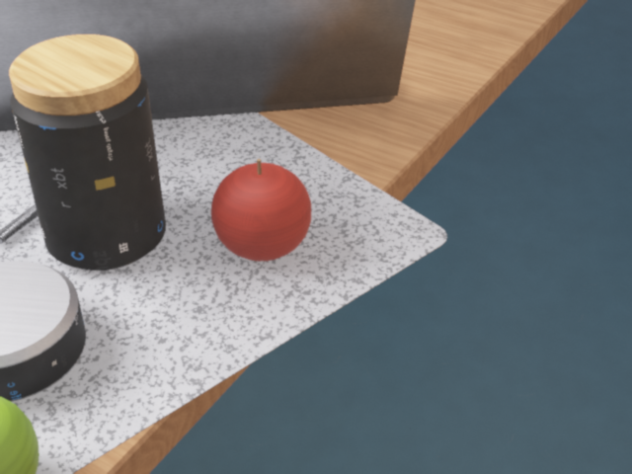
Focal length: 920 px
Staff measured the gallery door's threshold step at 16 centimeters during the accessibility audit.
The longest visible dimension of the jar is 14.2 centimeters.
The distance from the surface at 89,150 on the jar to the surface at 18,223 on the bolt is 11.6 centimeters.
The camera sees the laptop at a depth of 65.9 centimeters.
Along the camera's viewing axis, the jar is 51.3 centimeters out.
